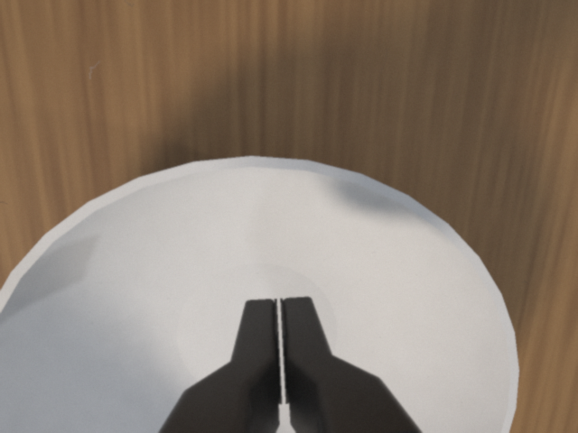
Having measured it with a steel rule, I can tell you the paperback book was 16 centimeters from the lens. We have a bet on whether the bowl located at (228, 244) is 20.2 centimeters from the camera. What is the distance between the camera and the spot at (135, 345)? About 18.4 centimeters
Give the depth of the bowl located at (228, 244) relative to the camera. About 17.6 centimeters
